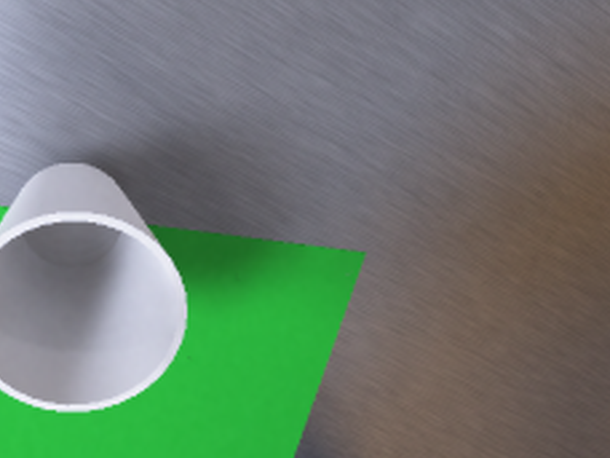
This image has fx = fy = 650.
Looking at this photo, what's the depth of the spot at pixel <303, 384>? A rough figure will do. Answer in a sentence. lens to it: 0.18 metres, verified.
The camera is 0.18 metres from the spot at pixel <303, 384>.
